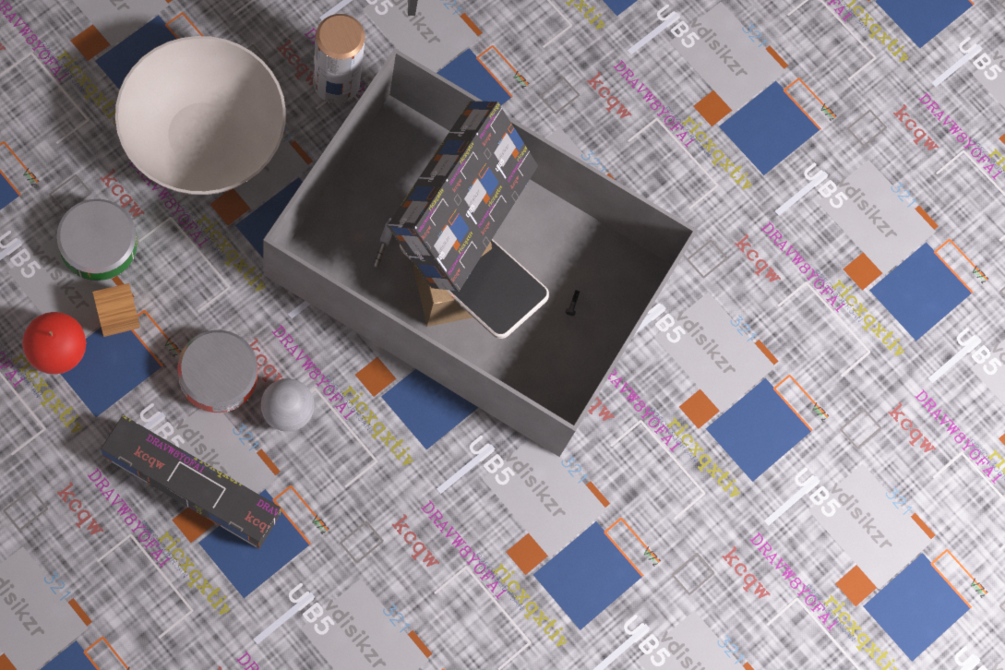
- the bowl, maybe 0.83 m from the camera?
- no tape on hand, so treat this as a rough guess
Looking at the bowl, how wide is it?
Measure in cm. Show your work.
Depth ≈ 230.0 cm
Endpoints: (142, 57), (258, 172)
Apparent size = √((258 − 142)² + (172 − 57)²) = 163 px
Focal length ≈ 2090 px
Physical size = depth × apparent size / focal length = 230.0 × 163 / 2090 = 17.9 cm
